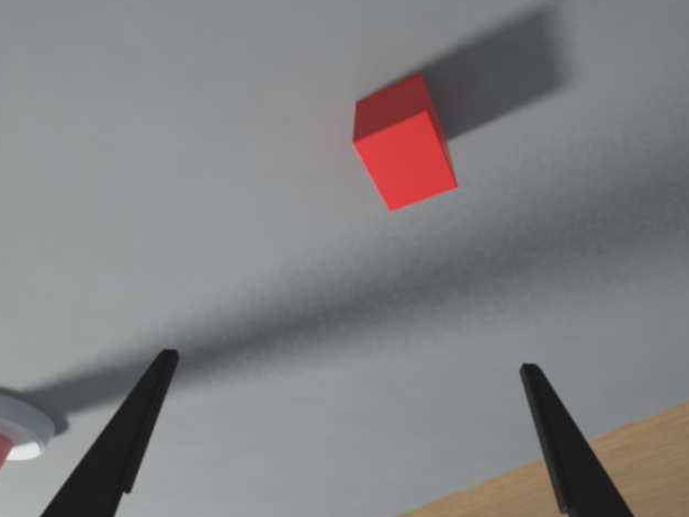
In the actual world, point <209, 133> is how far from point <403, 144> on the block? 91 mm.
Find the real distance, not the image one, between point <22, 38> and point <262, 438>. 336 mm.
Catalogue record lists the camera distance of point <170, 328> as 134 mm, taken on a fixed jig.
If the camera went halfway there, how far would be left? 67 mm.
